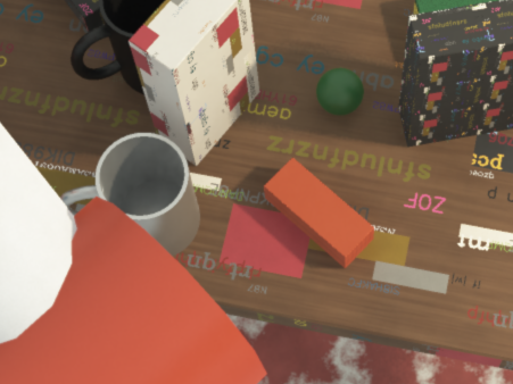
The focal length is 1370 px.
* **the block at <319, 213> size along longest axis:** 3.6 inches
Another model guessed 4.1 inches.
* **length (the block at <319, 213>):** 3.6 inches
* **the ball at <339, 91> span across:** 1.5 inches
